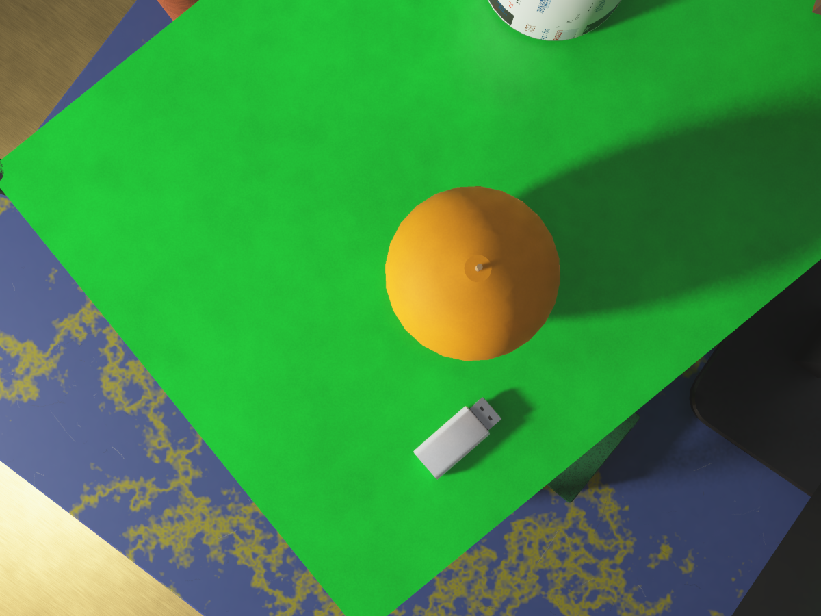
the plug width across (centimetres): 1.8
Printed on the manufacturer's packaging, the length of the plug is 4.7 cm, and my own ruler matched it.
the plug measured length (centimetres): 4.7
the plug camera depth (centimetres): 48.2
